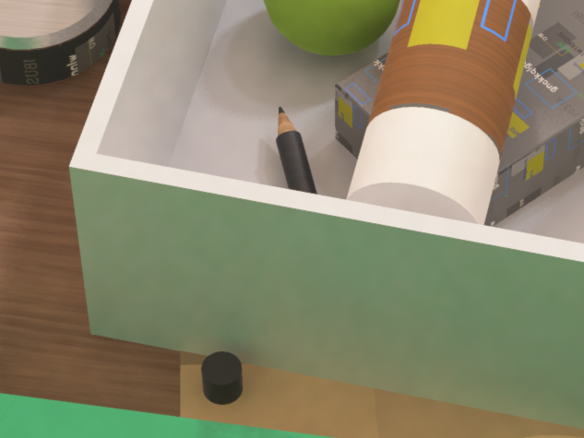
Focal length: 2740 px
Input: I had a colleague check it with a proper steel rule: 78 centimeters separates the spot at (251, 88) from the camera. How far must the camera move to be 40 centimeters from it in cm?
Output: 38
